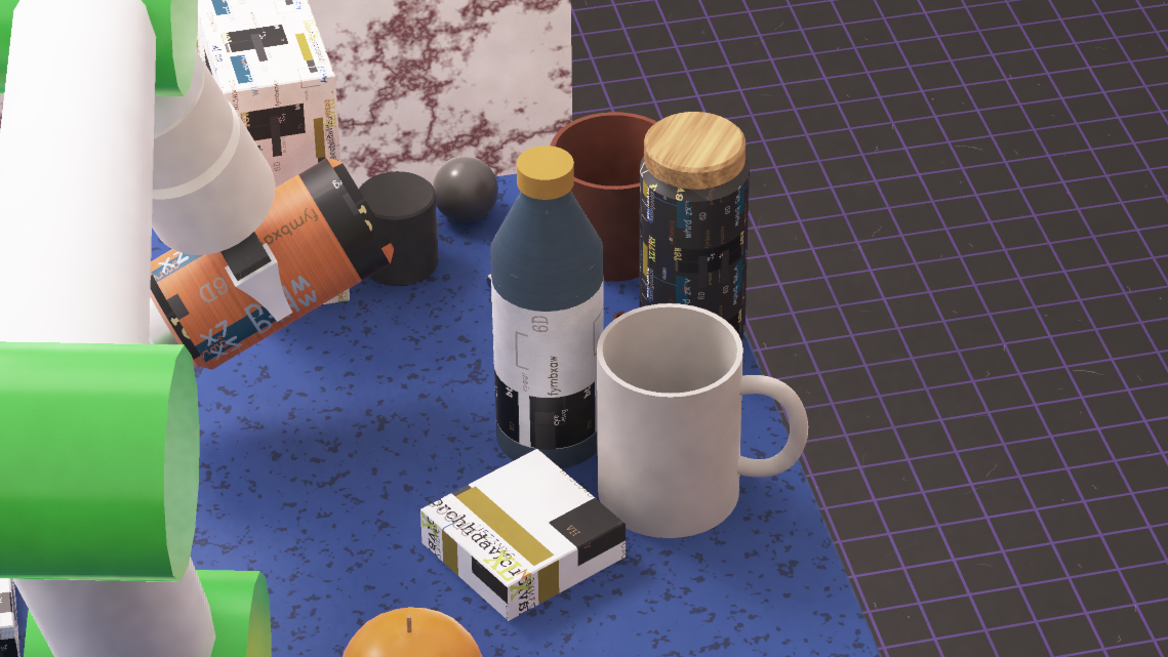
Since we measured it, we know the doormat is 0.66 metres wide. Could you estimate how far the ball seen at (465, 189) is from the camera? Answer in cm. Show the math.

Physical size ≈ 3.7 cm
Edges: (435, 189), (497, 189)
Apparent size = 497 - 435 = 62 px
Focal length ≈ 3510 px
Distance from the camera = focal length * physical size / apparent size = 3510 * 3.7 / 62 = 209.5 cm
